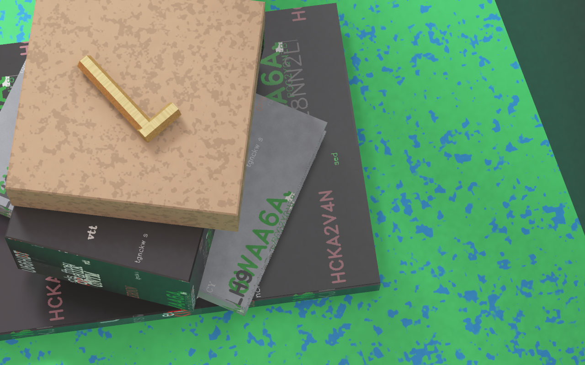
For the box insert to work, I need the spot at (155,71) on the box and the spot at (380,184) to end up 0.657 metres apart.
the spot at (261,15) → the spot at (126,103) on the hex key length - 0.086 metres
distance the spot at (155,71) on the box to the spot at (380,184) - 0.182 metres
